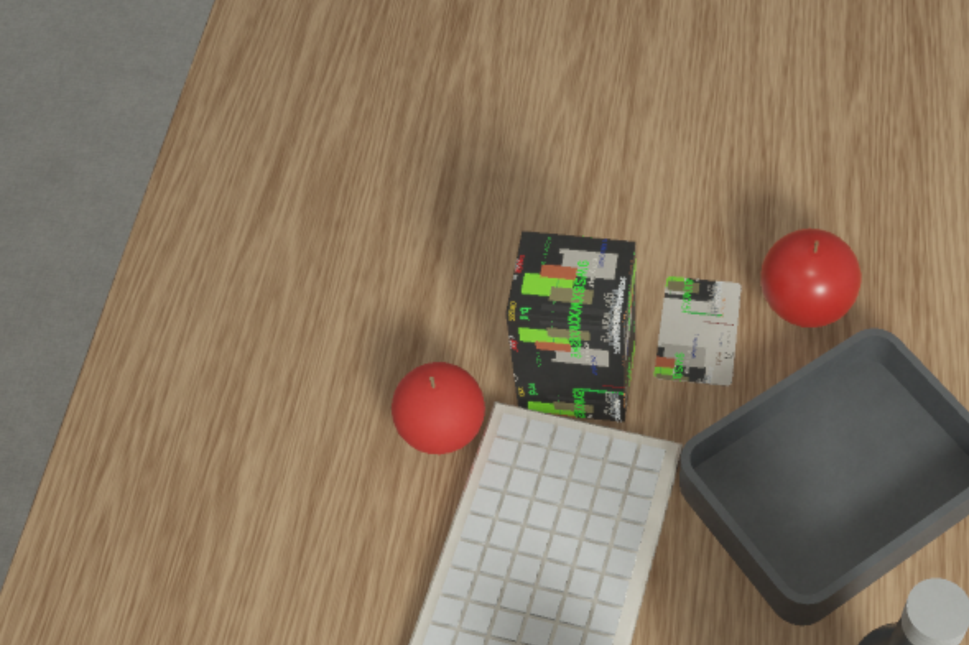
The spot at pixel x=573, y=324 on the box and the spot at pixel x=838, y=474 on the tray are 21.1 cm apart.
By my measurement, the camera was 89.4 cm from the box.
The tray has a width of 18.3 cm.
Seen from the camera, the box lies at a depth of 89.4 cm.
